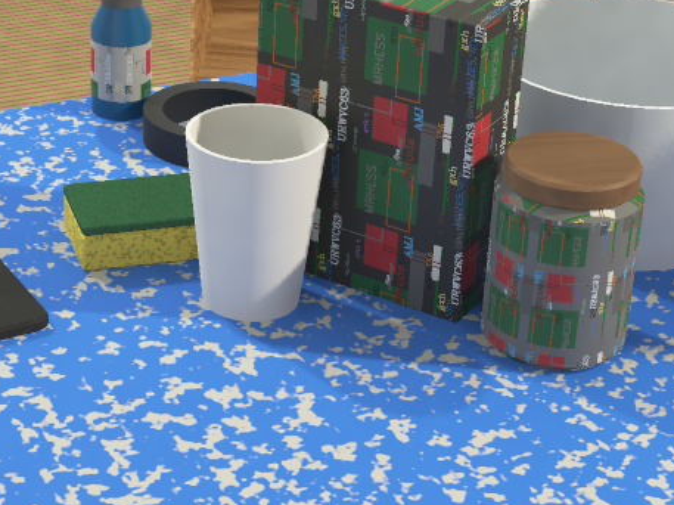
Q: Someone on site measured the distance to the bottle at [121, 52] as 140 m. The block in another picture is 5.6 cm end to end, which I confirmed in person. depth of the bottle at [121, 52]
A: Roughly 140 cm. The 140 m figure must have the wrong number or unit.
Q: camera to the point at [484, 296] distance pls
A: Approx. 116.3 cm.
